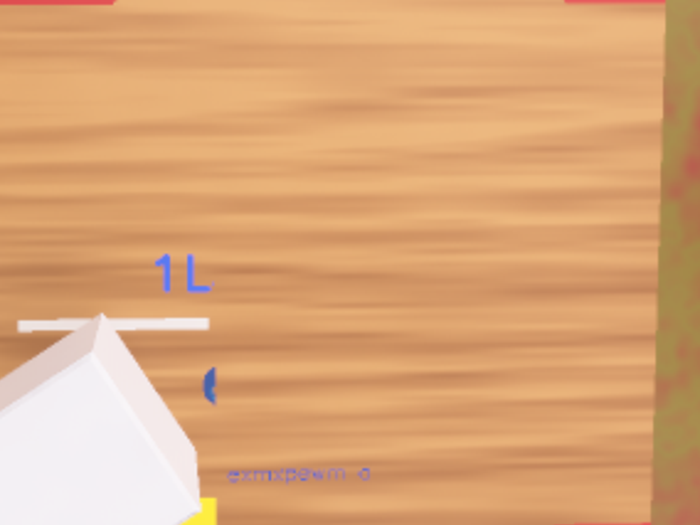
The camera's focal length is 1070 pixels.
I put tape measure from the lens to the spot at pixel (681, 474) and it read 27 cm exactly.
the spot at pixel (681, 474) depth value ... 27 cm.
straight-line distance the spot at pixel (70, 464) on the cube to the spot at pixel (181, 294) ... 5.1 cm.
